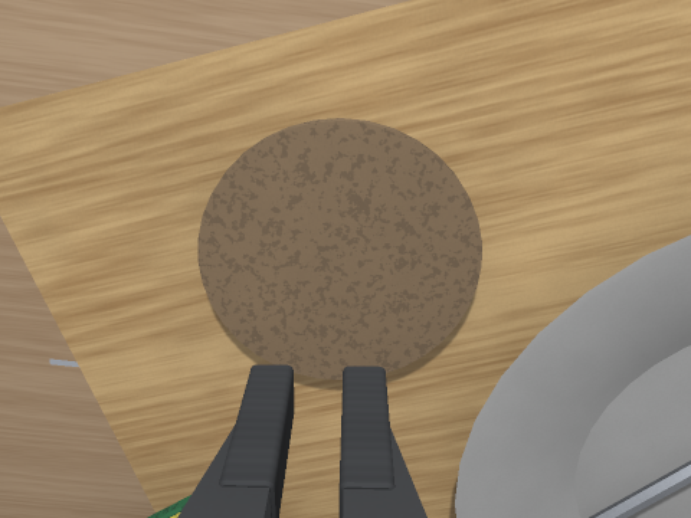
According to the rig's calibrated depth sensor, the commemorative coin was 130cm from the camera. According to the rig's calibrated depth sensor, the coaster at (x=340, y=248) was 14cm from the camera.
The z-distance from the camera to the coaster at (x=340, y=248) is 14cm.
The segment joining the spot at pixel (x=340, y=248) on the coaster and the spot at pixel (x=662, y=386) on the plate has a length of 9.6cm.
